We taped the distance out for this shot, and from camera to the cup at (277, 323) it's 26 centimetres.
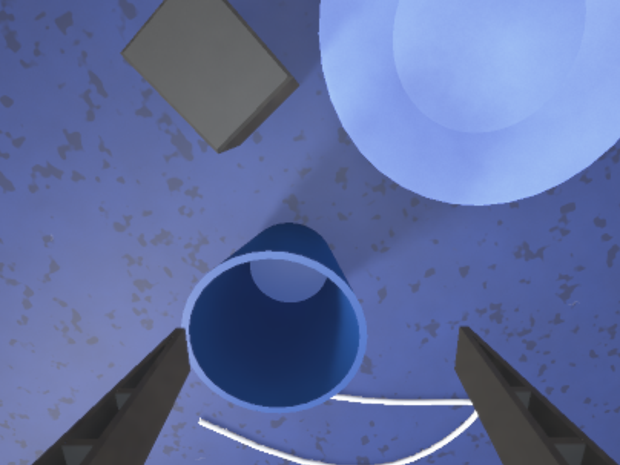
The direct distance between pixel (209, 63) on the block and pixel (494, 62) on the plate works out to 16.6 centimetres.
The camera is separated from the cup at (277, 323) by 26 centimetres.
